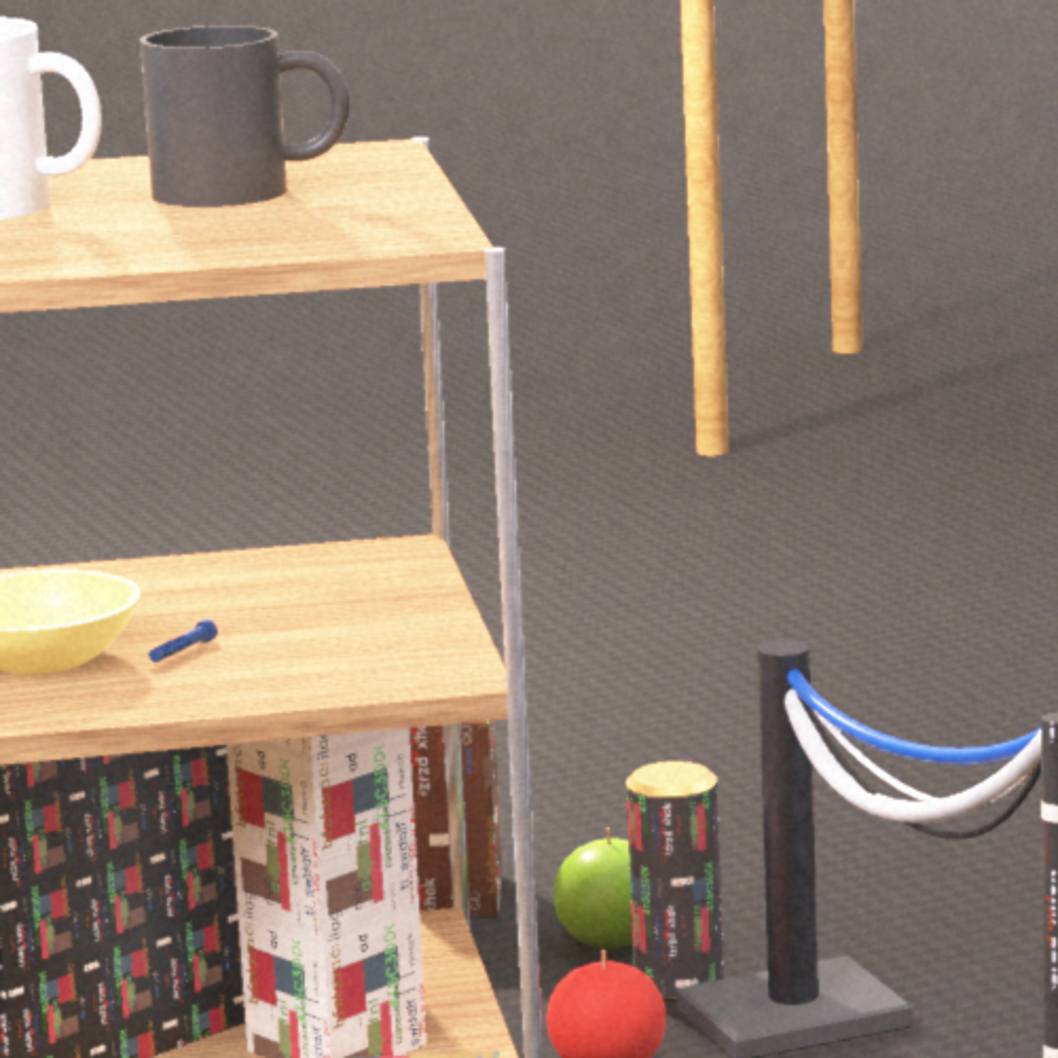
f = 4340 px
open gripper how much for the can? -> 0.05 meters.
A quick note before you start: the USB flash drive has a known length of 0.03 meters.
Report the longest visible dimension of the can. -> 0.13 meters.
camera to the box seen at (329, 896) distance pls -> 2.38 meters.
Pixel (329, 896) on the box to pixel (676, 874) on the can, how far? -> 0.23 meters.
